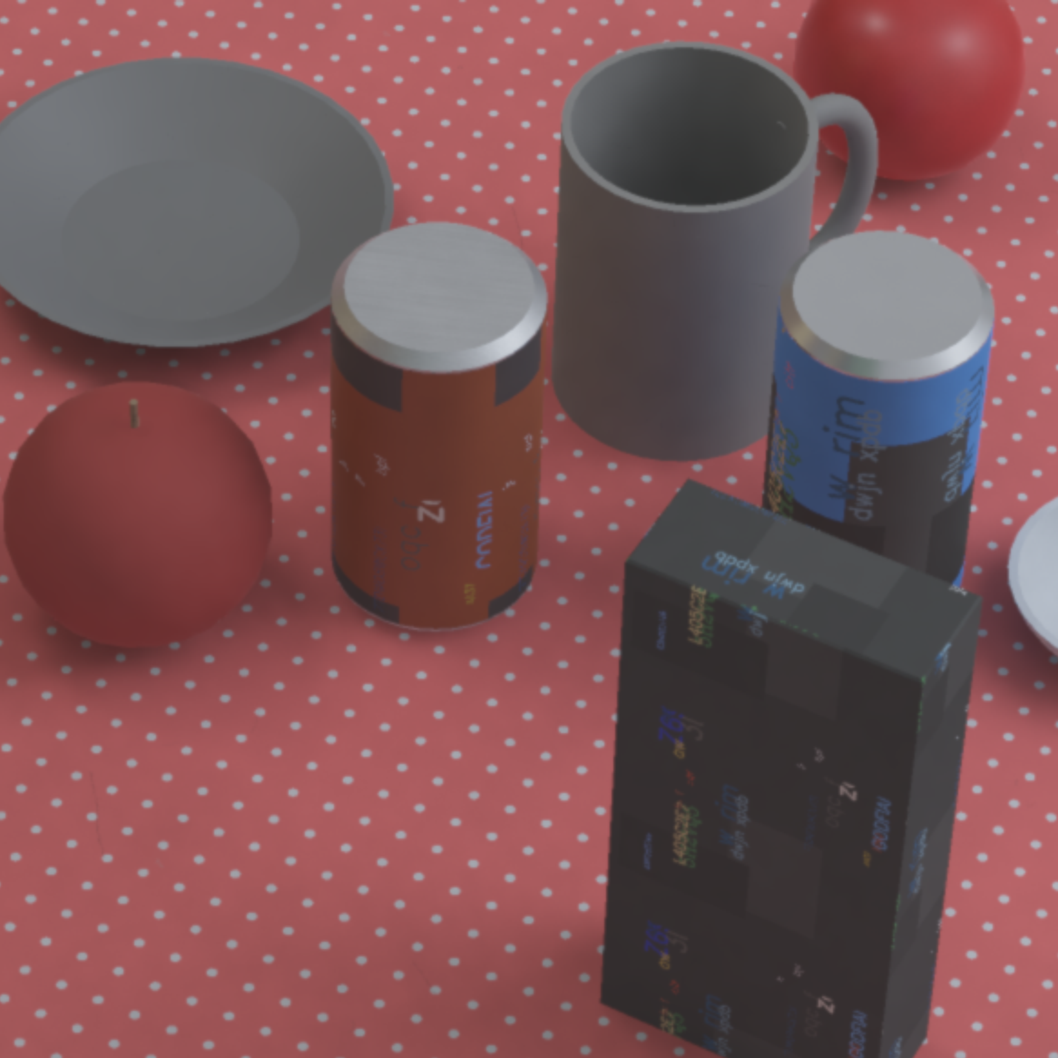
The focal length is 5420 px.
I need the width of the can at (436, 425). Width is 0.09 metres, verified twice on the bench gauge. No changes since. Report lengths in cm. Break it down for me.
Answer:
Real size ≈ 9.0 cm (as stated)
There's nothing to calculate: the width is 9.0 cm.
